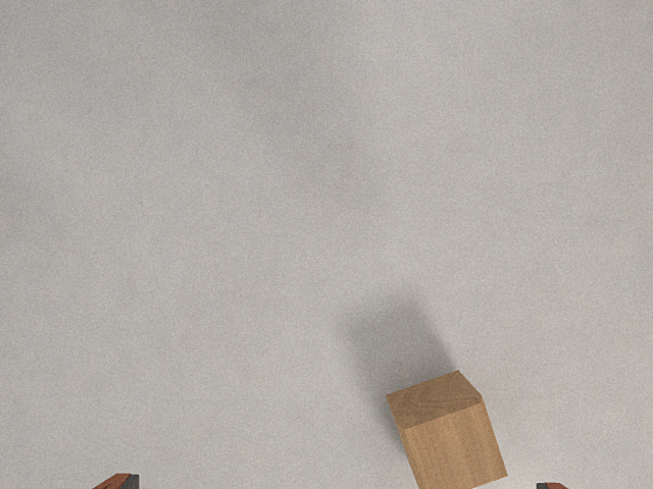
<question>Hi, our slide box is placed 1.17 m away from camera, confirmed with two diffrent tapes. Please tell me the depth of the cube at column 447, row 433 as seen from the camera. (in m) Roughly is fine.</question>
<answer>0.15 m.</answer>
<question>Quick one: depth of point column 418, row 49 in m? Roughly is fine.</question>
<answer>0.17 m.</answer>
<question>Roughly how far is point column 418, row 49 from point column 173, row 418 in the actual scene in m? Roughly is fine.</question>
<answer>0.15 m.</answer>
